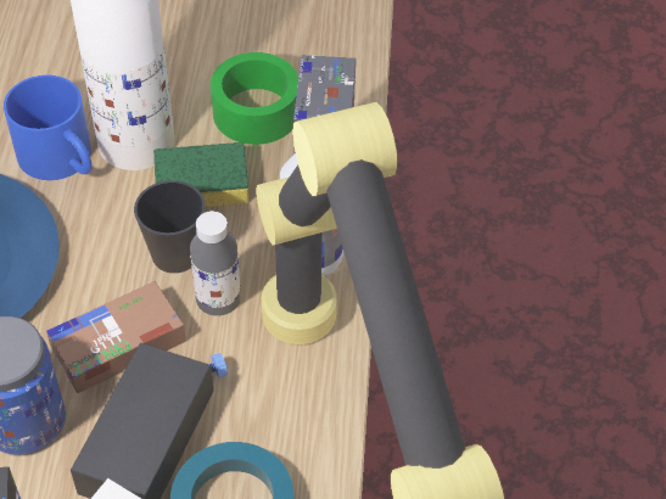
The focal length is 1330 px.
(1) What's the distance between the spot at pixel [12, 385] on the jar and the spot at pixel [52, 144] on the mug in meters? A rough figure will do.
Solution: Somewhere around 0.35 meters.
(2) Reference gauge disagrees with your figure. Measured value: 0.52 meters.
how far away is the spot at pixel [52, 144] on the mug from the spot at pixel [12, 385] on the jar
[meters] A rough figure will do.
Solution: It's 0.52 meters.
